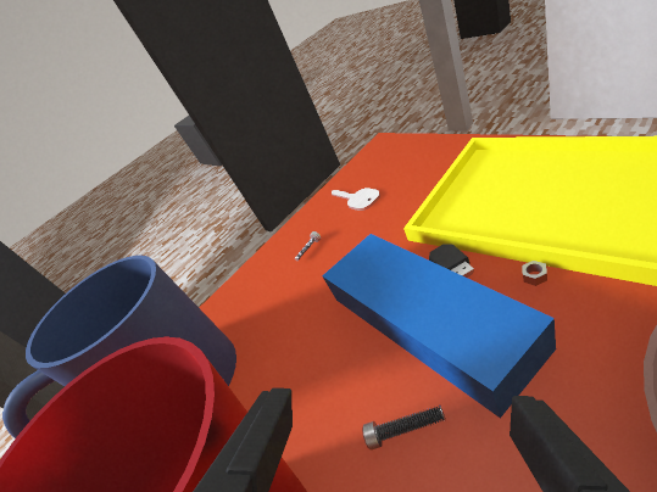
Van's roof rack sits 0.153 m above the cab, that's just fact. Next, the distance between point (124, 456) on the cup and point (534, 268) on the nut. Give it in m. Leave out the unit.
0.232
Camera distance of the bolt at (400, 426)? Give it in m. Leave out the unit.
0.19
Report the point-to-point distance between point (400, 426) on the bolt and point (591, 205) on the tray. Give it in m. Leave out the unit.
0.187
